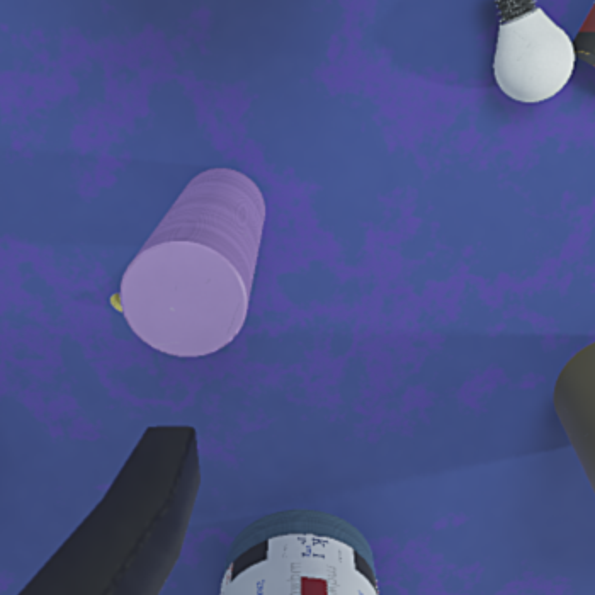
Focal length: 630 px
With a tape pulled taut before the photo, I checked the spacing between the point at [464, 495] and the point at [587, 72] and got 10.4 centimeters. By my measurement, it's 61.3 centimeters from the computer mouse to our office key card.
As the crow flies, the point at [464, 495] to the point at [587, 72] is 10.4 centimeters.
